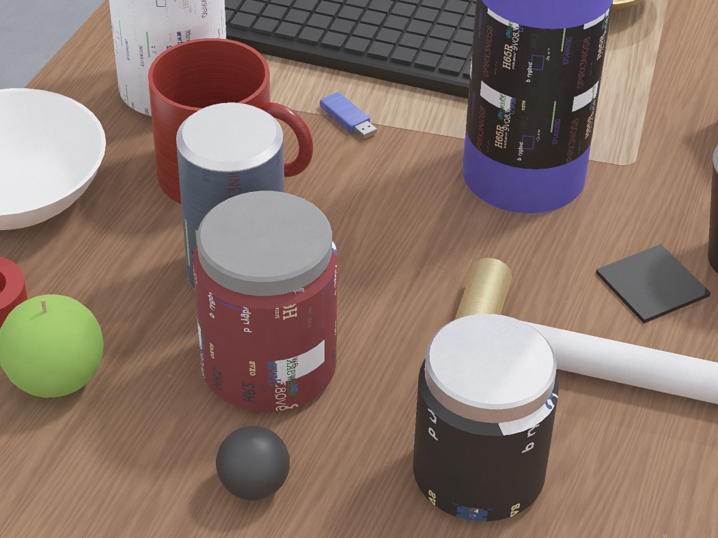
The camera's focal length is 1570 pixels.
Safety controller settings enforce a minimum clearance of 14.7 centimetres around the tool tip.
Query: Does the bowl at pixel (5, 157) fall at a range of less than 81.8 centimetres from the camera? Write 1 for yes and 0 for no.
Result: 0
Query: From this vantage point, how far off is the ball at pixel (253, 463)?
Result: roughly 88.6 centimetres
